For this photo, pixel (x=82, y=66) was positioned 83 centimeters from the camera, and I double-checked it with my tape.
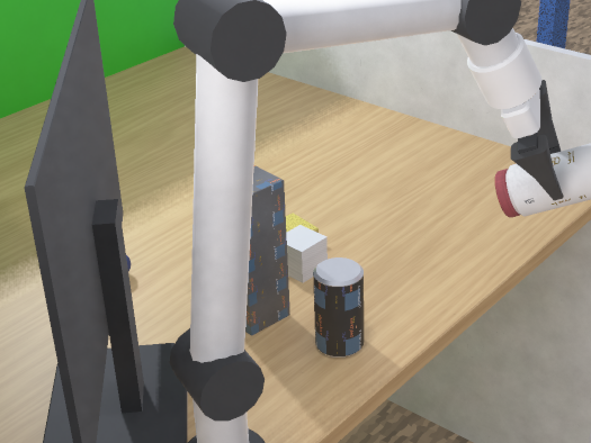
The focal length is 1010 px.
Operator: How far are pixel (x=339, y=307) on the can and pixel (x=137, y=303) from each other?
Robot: 24 centimeters
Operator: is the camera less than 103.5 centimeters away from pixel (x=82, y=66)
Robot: yes
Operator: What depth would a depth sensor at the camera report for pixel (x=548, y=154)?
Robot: 82 centimeters
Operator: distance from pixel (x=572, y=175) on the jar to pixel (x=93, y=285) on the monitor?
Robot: 41 centimeters
